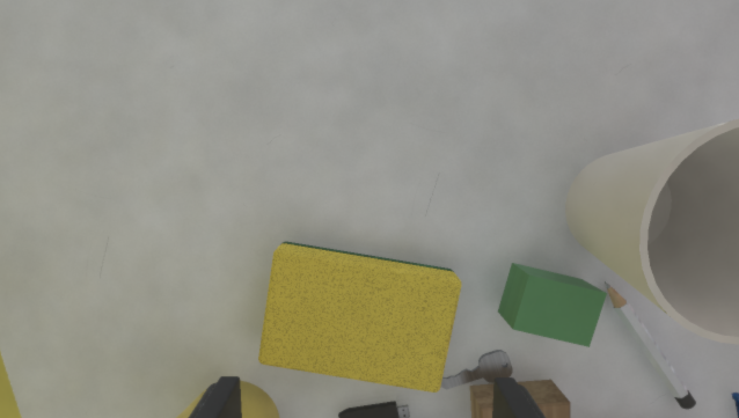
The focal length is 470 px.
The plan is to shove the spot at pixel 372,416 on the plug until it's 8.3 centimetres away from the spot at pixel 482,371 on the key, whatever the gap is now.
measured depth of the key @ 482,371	28.8 centimetres.
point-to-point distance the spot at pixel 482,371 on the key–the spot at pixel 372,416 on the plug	7.3 centimetres.
